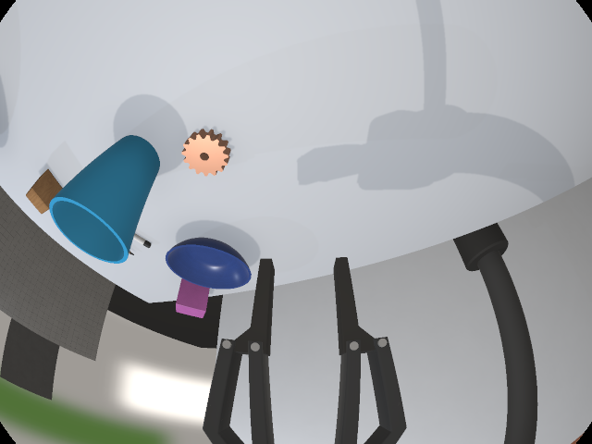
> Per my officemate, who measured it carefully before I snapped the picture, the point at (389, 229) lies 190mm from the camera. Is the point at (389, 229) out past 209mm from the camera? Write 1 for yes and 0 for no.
0
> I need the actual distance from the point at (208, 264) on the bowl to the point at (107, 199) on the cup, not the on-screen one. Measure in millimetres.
Approx. 154mm.
